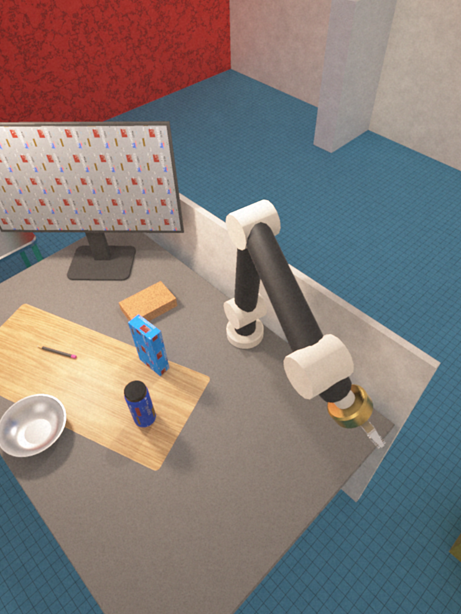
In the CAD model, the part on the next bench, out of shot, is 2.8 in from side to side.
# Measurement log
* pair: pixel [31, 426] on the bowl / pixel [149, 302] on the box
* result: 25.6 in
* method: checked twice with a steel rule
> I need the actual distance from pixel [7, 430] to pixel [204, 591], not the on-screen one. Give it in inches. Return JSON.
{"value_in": 33.6}
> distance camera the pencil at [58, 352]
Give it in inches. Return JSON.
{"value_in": 71.5}
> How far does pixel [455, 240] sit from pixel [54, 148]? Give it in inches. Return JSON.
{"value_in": 122.3}
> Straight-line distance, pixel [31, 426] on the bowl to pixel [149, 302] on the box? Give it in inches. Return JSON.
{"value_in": 25.6}
